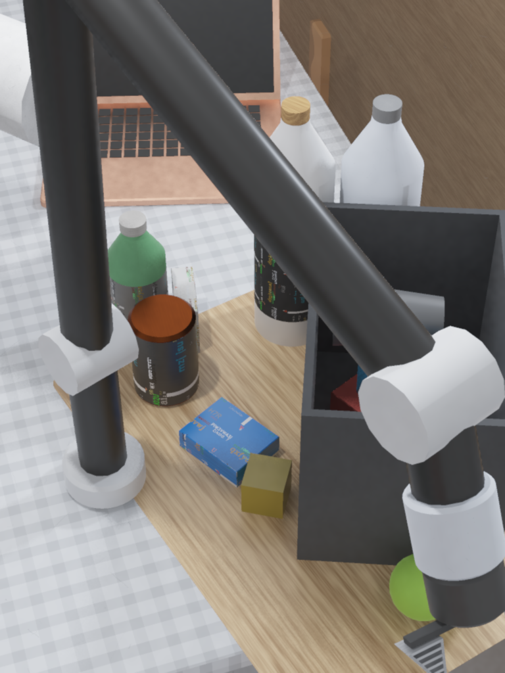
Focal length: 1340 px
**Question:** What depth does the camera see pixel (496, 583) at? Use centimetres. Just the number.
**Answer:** 91.9

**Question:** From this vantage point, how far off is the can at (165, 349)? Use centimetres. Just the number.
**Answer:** 143.3

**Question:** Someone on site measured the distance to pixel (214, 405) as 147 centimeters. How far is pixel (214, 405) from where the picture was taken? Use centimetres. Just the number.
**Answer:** 147

